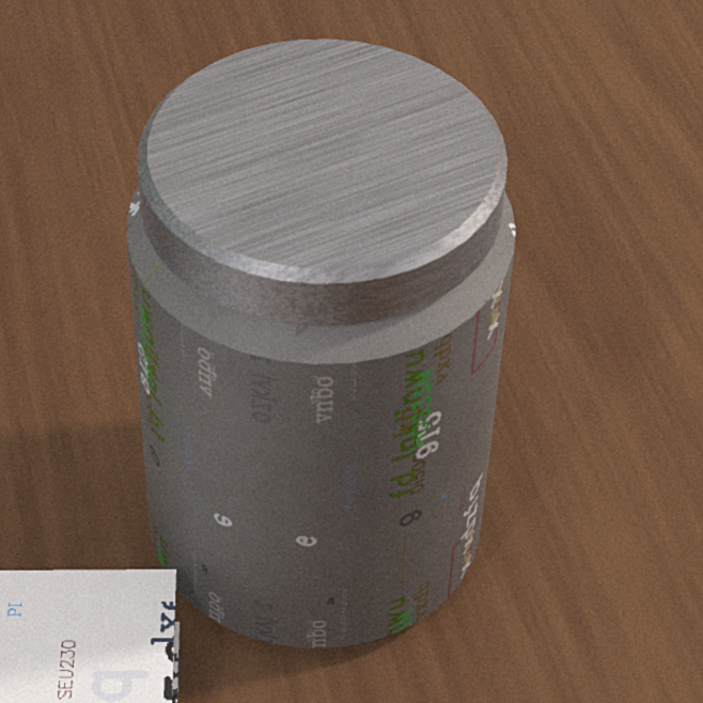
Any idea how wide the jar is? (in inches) 3
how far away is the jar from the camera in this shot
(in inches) 14.6
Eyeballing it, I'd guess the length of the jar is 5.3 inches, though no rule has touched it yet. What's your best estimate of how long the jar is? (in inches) 5.2
